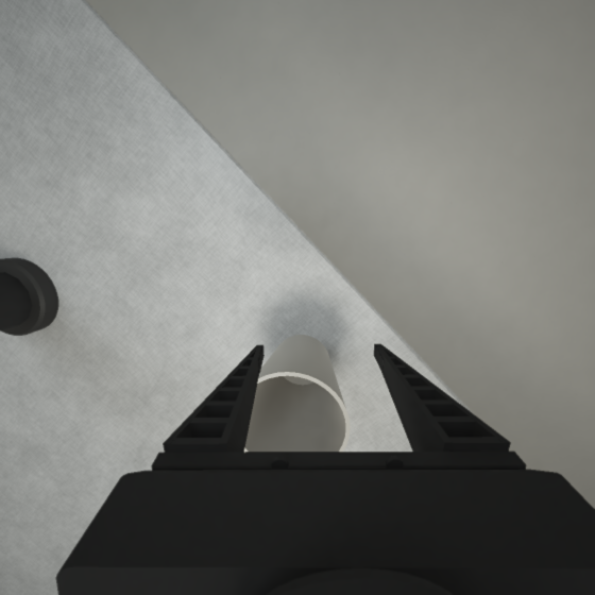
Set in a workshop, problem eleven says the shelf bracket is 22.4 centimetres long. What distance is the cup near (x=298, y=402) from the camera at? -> 30.1 centimetres
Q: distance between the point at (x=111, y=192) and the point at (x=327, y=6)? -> 88.8 centimetres
